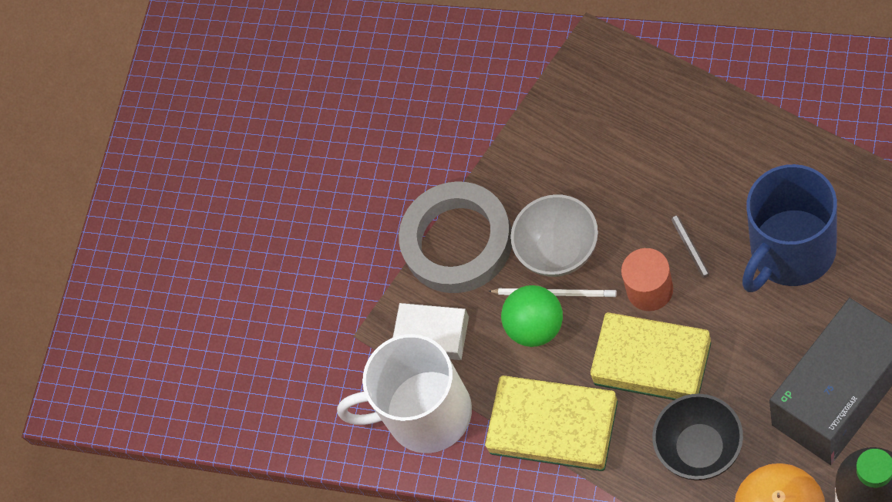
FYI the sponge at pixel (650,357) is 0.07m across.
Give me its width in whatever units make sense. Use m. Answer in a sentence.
The physical width of the sponge at pixel (650,357) comes out to 0.07m.

